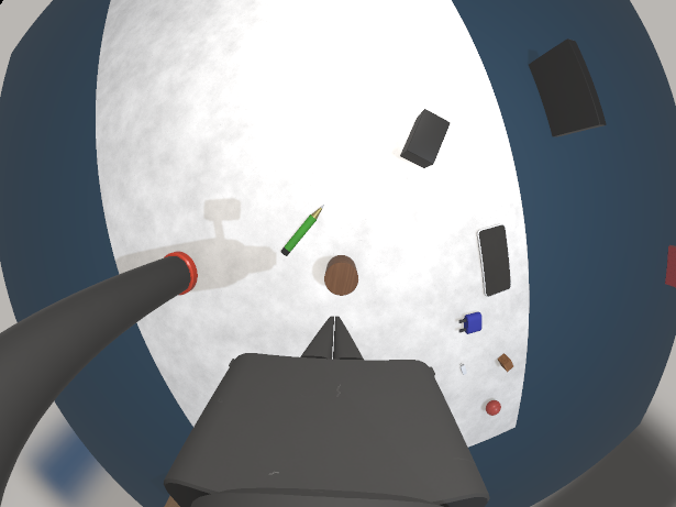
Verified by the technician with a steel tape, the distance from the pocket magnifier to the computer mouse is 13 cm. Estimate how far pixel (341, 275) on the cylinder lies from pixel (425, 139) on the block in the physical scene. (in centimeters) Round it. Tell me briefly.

Close to 26 cm.

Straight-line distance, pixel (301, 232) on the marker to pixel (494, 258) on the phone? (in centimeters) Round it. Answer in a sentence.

They're about 38 cm apart.

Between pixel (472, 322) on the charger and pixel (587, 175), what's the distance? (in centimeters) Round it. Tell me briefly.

Straight line: 168 cm.

